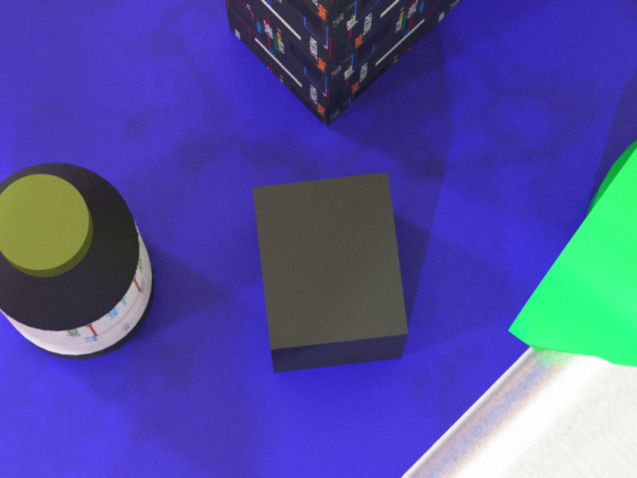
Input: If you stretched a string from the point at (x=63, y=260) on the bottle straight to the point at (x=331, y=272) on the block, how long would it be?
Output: 0.101 metres.
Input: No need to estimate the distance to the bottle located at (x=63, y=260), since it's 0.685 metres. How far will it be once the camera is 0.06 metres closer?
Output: 0.625 metres.
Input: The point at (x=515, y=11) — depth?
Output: 0.824 metres.
